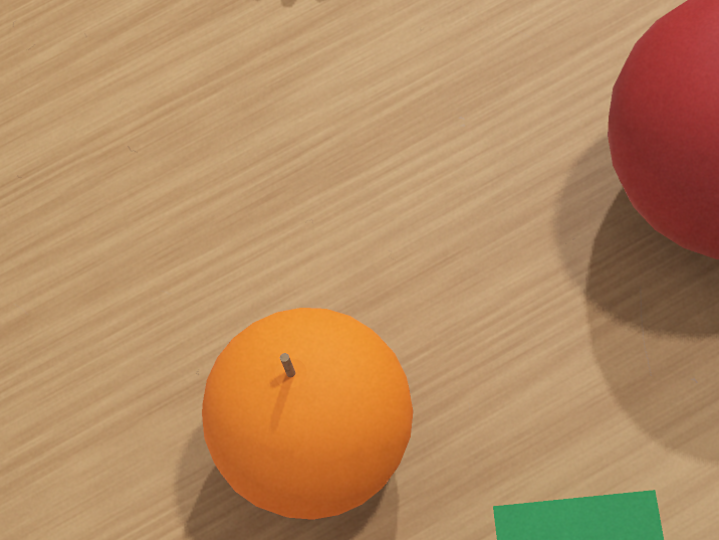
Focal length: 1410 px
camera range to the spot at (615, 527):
36 cm
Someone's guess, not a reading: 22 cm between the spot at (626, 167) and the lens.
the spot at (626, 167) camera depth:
41 cm
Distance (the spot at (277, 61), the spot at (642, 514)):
22 cm
